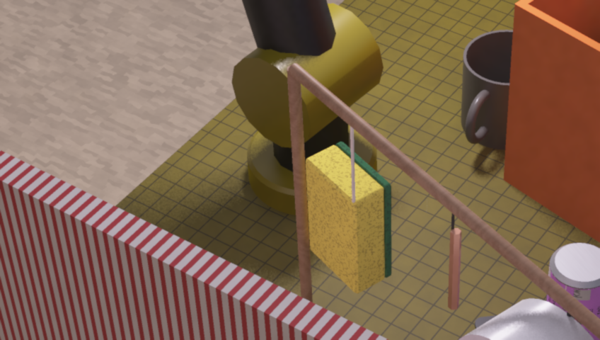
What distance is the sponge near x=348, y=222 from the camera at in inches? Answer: 44.1 in.
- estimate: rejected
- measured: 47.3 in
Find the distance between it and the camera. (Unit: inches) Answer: 47.3 in.
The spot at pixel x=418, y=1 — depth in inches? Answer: 75 in.
